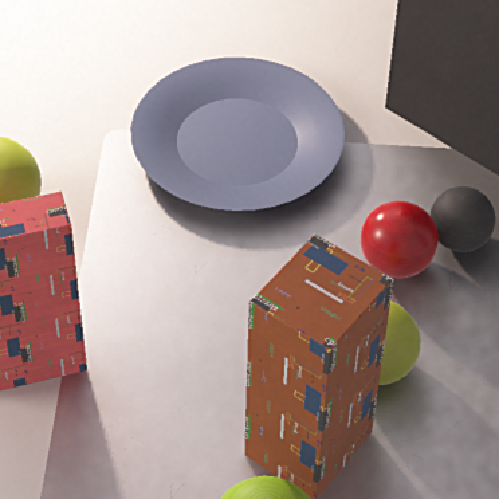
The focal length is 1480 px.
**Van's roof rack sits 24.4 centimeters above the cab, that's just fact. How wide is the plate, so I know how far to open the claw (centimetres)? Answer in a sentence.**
The plate has a width of 19.8 centimeters.

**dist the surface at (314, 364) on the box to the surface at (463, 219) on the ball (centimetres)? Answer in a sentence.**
The direct distance between the surface at (314, 364) on the box and the surface at (463, 219) on the ball works out to 30.2 centimeters.

